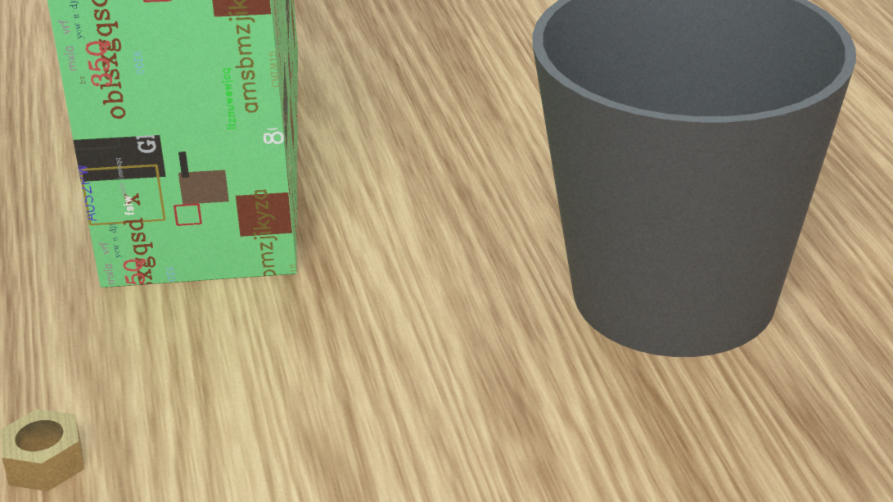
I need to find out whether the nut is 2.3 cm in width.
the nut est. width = 2 cm
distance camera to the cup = 39.5 cm
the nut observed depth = 39.9 cm
